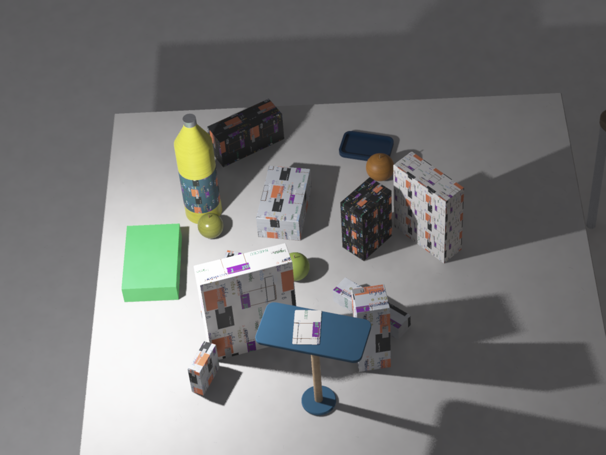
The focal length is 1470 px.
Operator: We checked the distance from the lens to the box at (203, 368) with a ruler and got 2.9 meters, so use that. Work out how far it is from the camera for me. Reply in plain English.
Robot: 2.9 meters.
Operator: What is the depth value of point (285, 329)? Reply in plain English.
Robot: It's 2.75 meters away.
